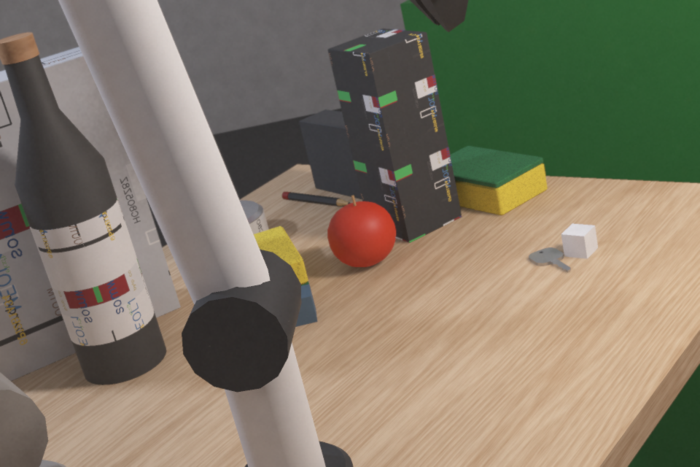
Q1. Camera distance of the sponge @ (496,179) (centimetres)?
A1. 105.7

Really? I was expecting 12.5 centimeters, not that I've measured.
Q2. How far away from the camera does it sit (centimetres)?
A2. 105.7

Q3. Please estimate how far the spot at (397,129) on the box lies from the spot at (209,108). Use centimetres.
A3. 327.5

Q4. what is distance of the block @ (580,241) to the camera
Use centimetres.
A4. 93.1

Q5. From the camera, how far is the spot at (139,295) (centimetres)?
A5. 90.7

